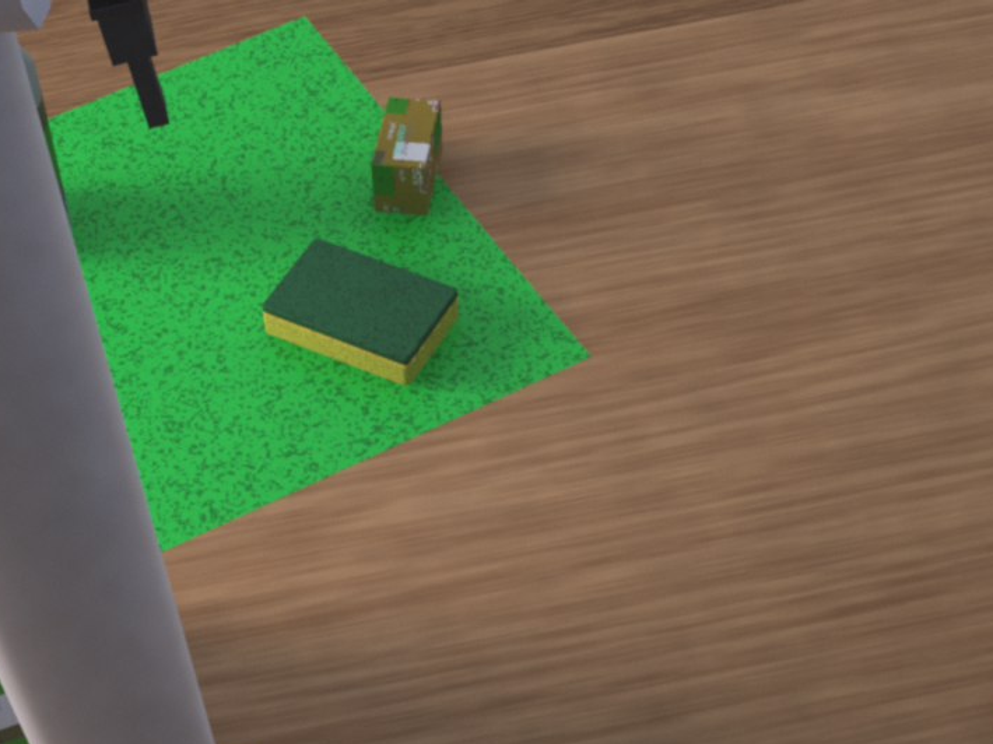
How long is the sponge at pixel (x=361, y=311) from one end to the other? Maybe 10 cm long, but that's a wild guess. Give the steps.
Distance ≈ 129.0 cm
Endpoints: (281, 280), (440, 340)
Size in the image = √((440 − 281)² + (340 − 280)²) = 170 px
Focal length ≈ 2190 px
Actual size = distance × size in the image ÷ focal length = 129.0 × 170 ÷ 2190 = 10.0 cm
